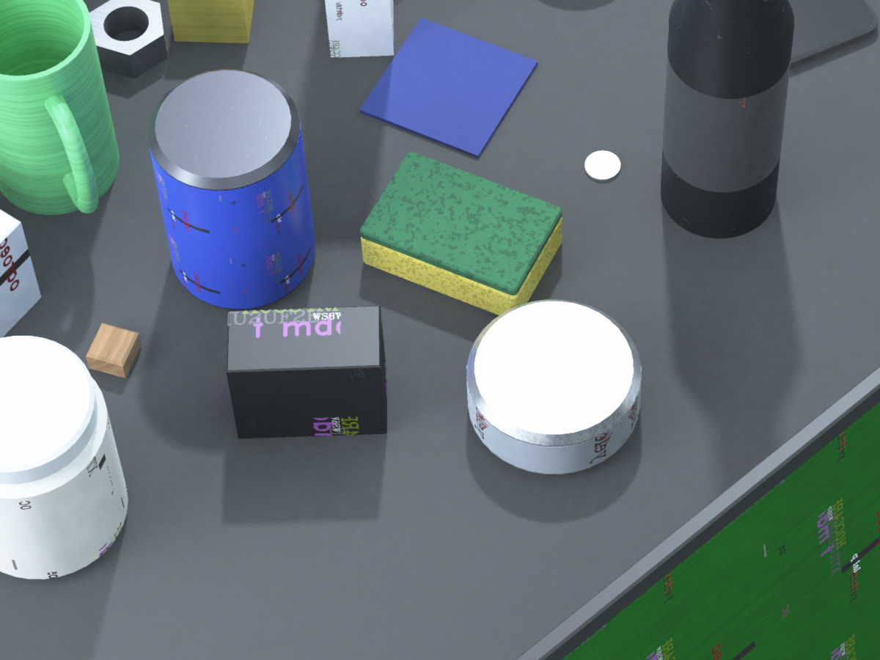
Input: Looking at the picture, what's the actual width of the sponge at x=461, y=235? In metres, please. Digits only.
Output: 0.06
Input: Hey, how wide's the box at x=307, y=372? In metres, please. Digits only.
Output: 0.08
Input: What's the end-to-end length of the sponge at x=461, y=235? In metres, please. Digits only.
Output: 0.09
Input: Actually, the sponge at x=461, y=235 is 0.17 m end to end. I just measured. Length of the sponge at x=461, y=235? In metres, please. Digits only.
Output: 0.17
